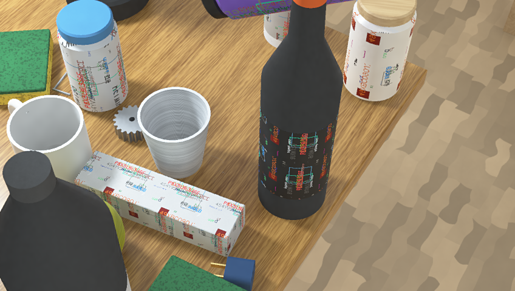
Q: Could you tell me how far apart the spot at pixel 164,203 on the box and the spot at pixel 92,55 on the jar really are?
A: Approximately 0.186 metres.
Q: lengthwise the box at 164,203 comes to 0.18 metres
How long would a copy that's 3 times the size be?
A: It works out to 0.54 metres.
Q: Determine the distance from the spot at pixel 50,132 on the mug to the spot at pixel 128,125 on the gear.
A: Straight line: 0.086 metres.
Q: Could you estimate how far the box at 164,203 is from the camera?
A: That's 0.771 metres.
